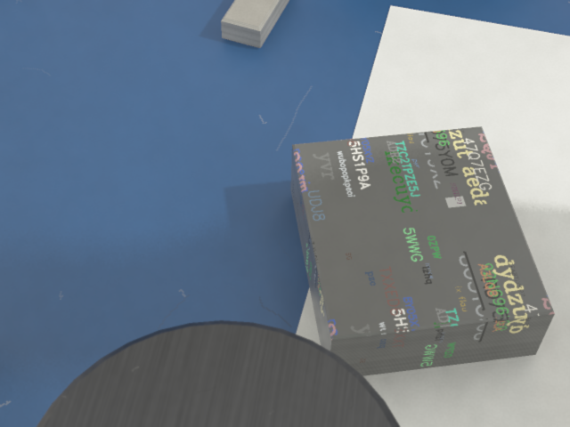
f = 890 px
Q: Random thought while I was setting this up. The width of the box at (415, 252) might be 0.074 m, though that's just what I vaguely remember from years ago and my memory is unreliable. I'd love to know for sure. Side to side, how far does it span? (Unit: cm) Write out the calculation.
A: Distance ~ 30.8 cm
Opposite edges: (305, 263), (524, 236)
Span in pixels = sqrt((524 - 305)**2 + (263 - 236)**2) = 221 px
Physical span = distance * span in pixels / focal length = 30.8 * 221 / 890 = 7.6 cm
